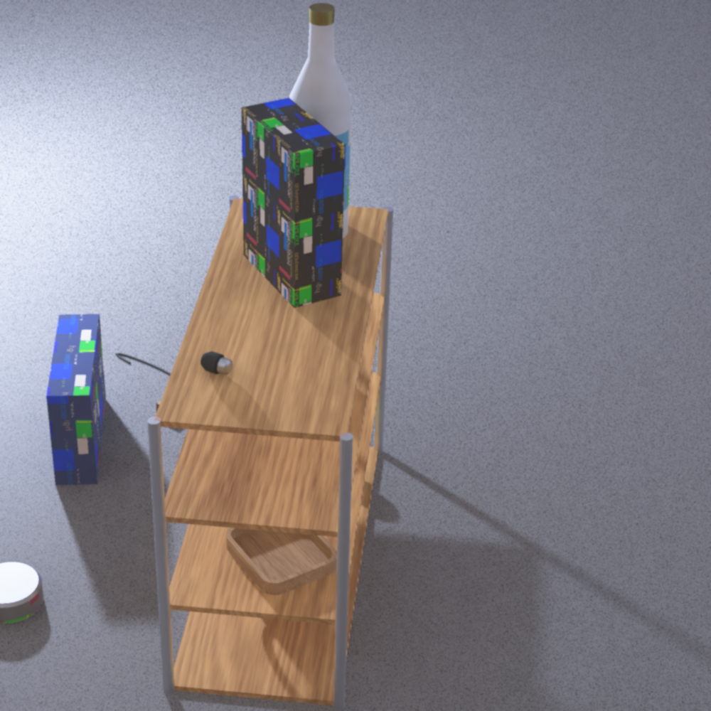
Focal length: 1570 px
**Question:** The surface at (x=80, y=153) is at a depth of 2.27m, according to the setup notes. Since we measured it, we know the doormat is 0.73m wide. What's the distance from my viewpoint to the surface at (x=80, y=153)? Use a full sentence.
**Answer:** Relative to the camera, the surface at (x=80, y=153) sits at a depth of 2.27m.

